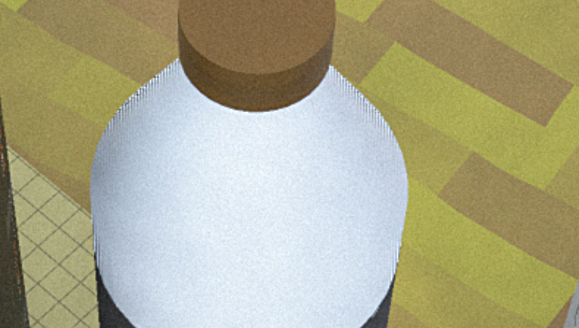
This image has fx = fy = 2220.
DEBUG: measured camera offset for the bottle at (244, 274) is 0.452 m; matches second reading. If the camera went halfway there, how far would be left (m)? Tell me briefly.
That would be 0.226 m.
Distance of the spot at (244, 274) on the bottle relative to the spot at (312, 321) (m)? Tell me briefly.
It comes to 0.021 m.
